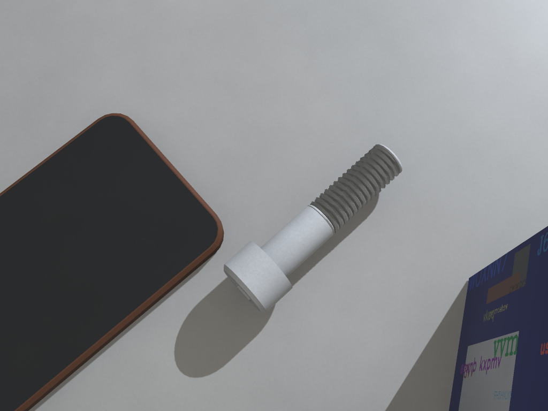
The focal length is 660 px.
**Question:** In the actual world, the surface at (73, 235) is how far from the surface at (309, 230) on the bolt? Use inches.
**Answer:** Roughly 3.8 inches

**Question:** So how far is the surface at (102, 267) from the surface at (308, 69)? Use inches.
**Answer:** Roughly 4.9 inches

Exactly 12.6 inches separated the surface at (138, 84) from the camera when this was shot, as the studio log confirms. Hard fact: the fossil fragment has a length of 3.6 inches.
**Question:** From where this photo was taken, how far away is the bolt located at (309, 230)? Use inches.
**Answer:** Roughly 10.9 inches

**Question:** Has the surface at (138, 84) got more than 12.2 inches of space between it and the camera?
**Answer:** Yep

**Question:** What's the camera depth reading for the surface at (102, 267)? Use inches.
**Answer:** Roughly 11.2 inches

